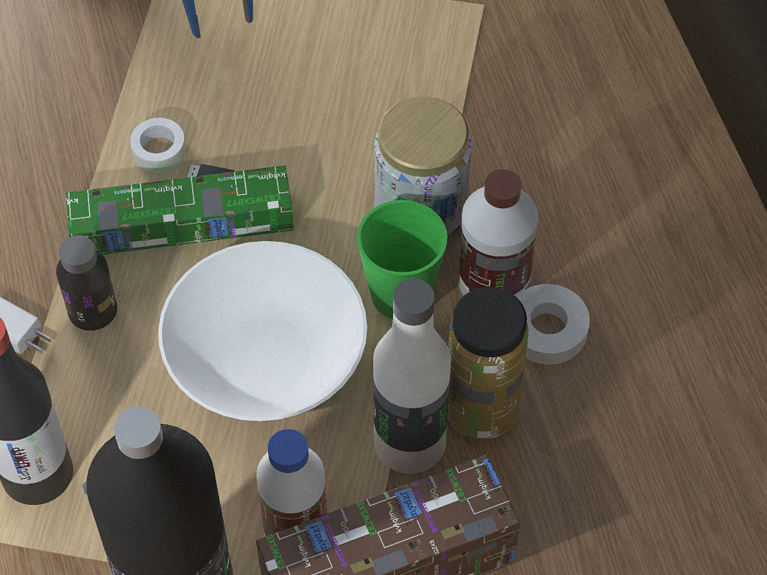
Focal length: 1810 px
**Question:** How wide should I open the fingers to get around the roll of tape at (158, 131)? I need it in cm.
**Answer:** Somewhere near 4.9 cm.

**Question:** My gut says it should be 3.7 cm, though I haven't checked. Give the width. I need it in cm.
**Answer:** 4.9 cm

